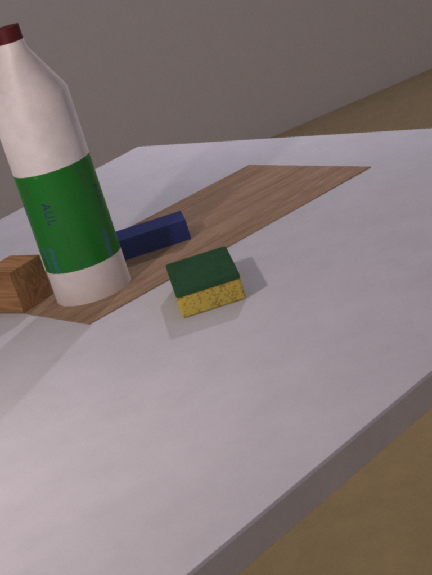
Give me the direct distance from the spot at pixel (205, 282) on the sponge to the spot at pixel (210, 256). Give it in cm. 8 cm.
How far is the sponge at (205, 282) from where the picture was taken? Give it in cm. 147 cm.
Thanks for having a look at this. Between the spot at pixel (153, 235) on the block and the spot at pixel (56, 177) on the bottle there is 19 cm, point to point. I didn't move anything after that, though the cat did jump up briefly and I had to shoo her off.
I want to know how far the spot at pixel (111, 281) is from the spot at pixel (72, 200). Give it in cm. 10 cm.
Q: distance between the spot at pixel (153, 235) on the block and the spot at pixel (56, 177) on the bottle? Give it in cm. 19 cm.
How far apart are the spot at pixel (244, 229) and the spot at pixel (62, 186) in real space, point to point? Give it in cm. 24 cm.
